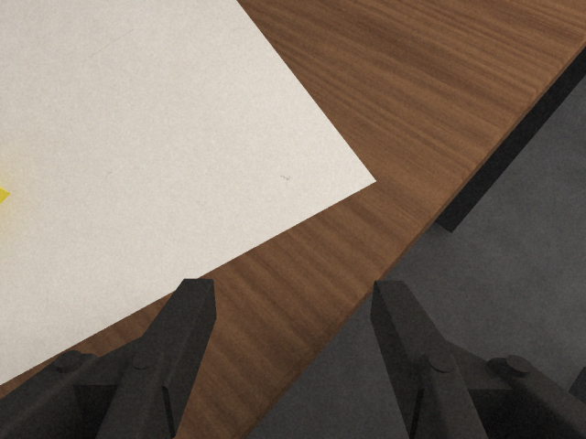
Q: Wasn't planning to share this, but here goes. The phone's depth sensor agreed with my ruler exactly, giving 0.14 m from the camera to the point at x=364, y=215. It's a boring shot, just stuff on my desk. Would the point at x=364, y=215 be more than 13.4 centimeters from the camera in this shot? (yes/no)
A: yes
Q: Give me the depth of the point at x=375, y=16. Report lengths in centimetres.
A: 18.7 centimeters
